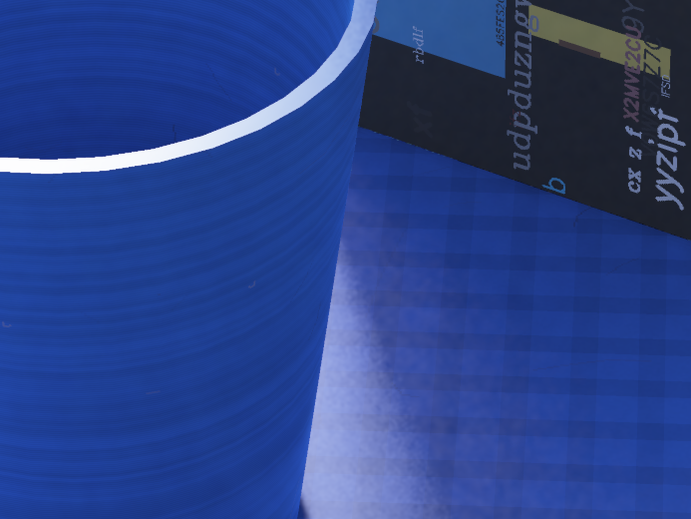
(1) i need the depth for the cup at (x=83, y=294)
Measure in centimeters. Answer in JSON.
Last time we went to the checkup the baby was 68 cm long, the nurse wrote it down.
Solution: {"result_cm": 55.9}
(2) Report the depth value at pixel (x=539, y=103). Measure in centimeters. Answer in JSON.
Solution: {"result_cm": 68}
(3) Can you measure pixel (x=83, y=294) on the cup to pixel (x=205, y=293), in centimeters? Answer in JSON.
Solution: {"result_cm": 1.7}
